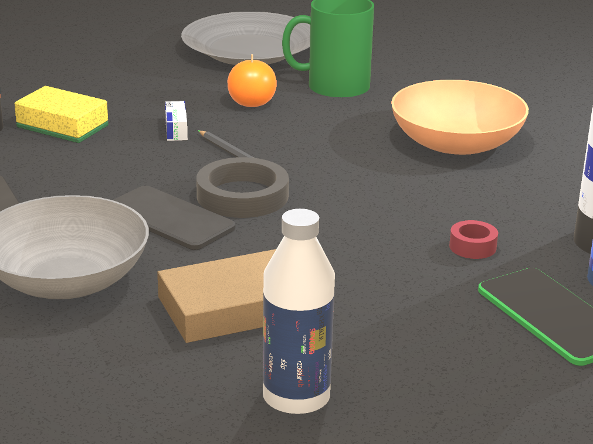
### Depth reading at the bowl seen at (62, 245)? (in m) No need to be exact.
Around 1.3 metres.

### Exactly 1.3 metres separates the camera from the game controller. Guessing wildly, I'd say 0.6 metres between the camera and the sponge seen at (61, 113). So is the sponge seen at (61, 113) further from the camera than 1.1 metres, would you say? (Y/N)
Y.

